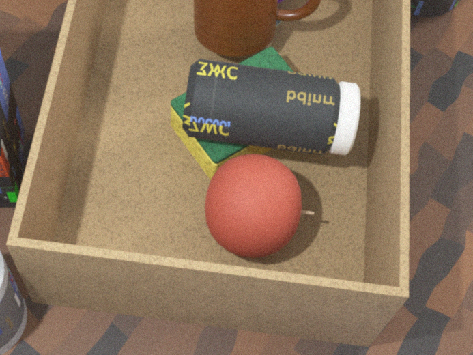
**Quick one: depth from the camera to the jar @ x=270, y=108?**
61.3 centimetres

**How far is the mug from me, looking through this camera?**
66.1 centimetres

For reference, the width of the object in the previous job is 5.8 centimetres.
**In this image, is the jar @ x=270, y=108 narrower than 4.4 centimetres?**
No

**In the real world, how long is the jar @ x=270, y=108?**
13 centimetres

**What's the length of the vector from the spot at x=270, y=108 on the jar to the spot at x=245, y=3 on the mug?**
10.1 centimetres

